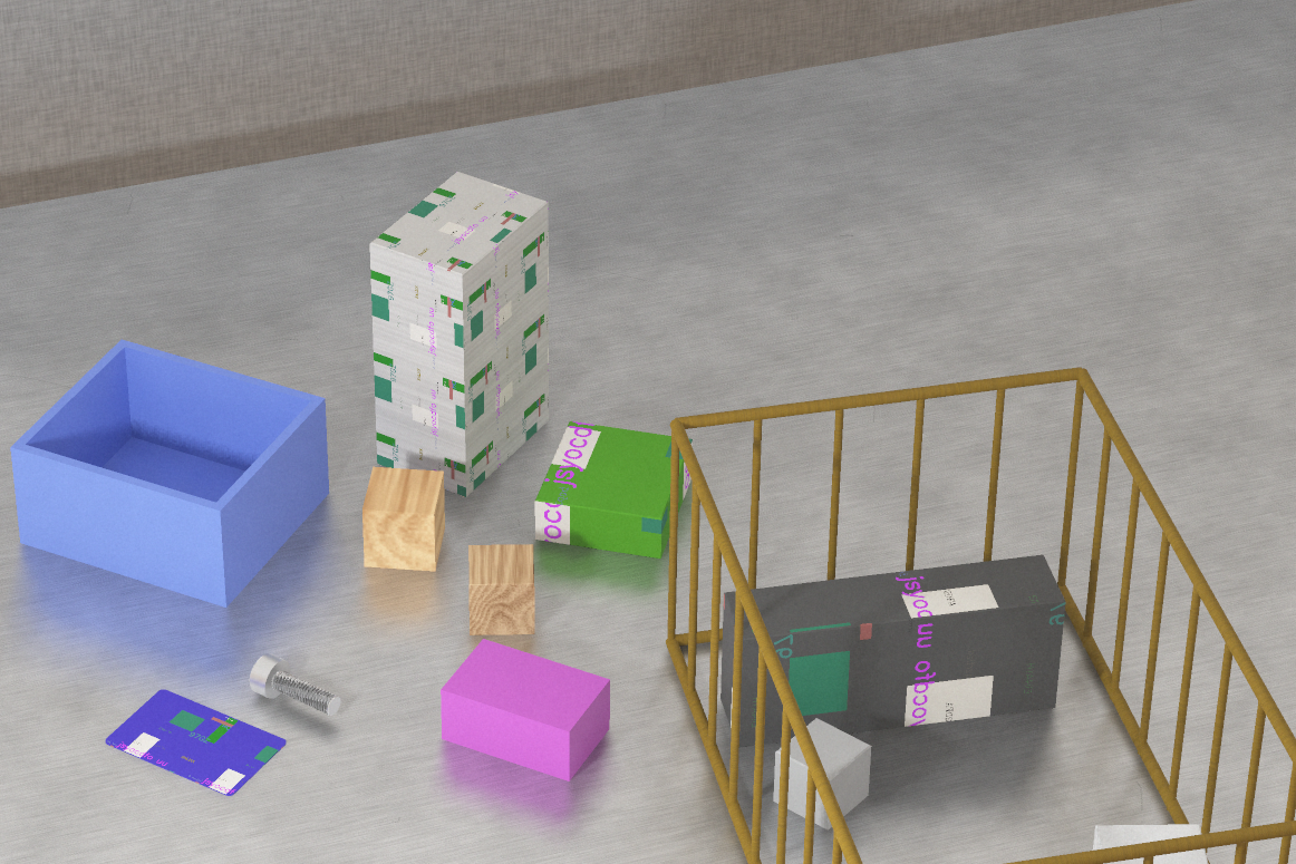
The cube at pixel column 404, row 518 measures 0.05 meters across.
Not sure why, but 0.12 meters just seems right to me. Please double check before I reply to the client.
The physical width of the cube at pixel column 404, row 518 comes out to 0.05 meters.
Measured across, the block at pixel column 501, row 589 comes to 0.04 meters.
